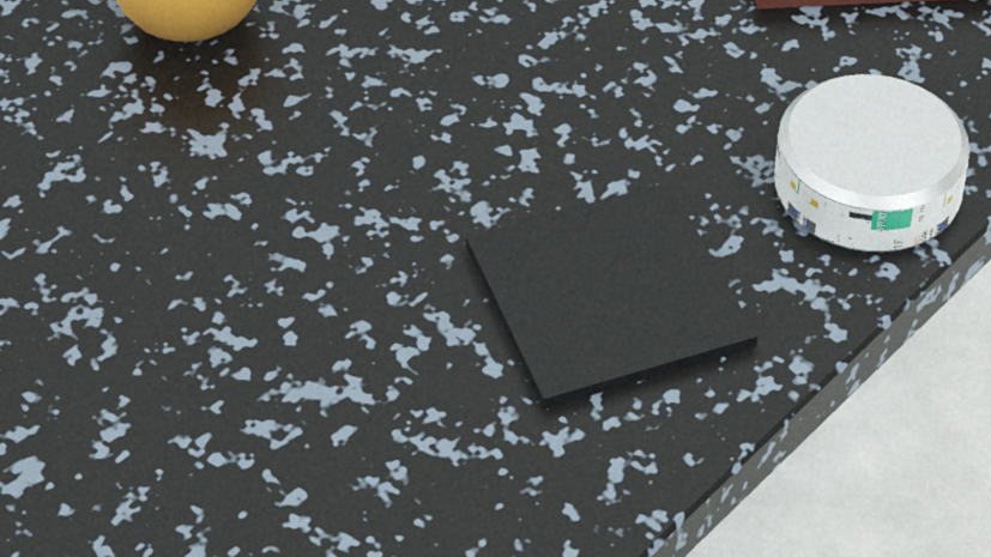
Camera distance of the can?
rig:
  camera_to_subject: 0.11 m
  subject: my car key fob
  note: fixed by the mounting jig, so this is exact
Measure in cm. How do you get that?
Real size ~ 8.3 cm
Opposite edges: (777, 147), (964, 178)
Apparent size = sqrt((964 - 777)**2 + (178 - 147)**2) = 190 px
Focal length ~ 2530 px
Depth = focal length * real size / apparent size = 2530 * 8.3 / 190 = 110.5 cm
